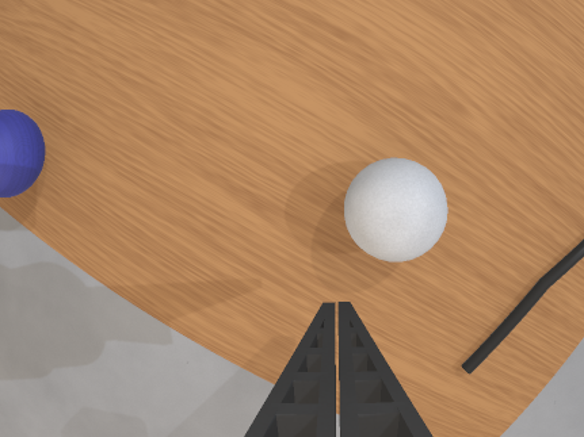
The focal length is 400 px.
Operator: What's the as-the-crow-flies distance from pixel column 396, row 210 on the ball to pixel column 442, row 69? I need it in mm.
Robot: 71 mm
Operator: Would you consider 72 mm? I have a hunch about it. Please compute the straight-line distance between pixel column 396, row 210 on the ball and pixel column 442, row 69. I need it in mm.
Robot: 71 mm
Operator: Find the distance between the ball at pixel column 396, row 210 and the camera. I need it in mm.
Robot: 130 mm
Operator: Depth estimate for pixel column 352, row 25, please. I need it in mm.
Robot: 154 mm
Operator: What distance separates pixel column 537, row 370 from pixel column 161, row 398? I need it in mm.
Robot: 211 mm
